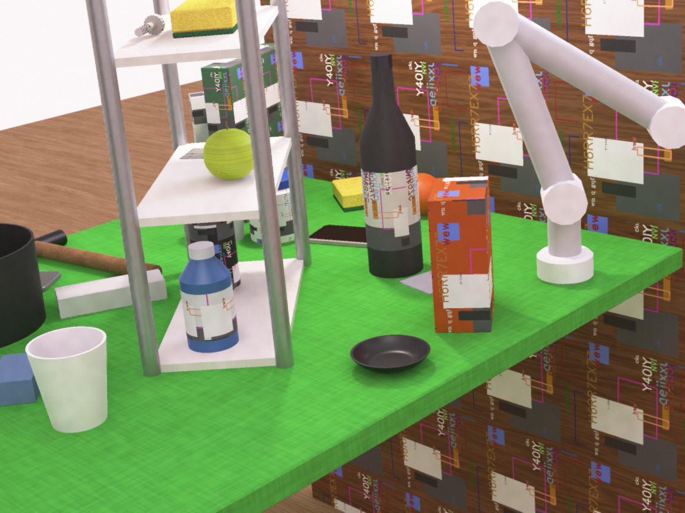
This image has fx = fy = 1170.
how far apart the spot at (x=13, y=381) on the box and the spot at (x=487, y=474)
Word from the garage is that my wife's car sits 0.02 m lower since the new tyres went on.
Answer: 1 m
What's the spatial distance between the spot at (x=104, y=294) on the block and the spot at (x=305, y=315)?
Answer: 0.3 m
